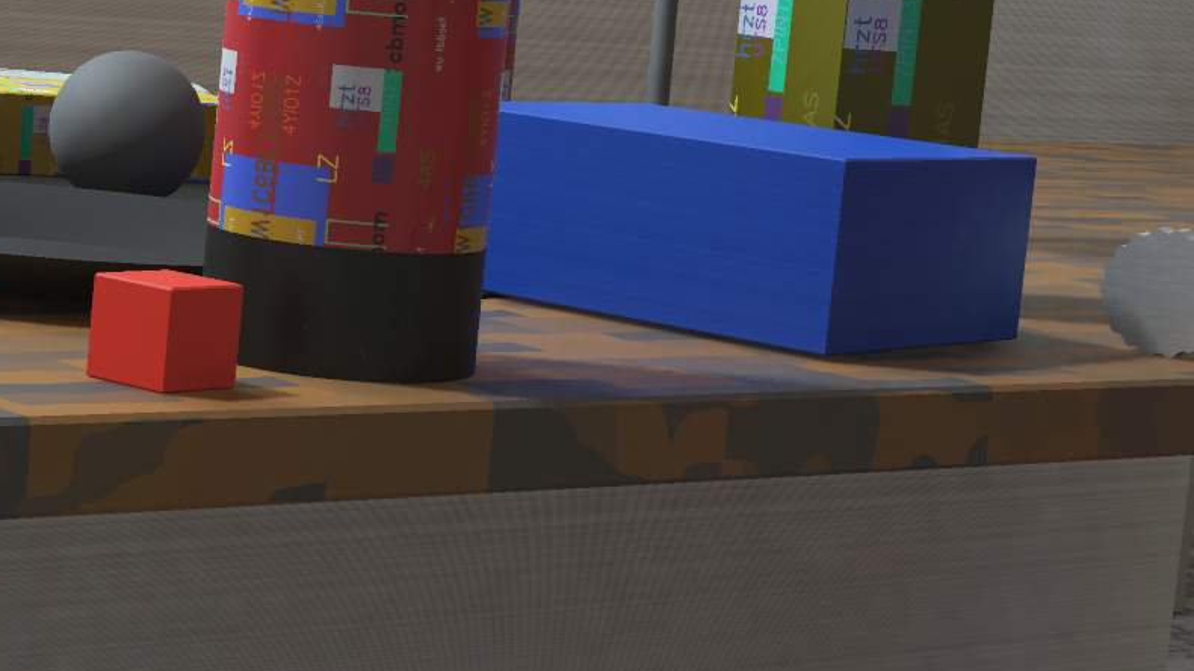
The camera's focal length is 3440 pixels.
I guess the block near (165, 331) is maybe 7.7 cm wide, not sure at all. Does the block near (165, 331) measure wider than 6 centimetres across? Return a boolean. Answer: False
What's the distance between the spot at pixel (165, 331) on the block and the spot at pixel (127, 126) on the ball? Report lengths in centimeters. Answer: 45.5 centimetres
